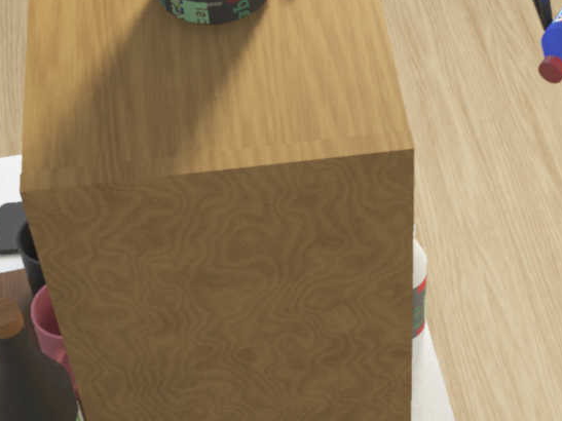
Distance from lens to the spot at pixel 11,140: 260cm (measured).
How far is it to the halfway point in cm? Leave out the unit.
130
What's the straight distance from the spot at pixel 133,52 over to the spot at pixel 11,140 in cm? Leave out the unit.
167.9
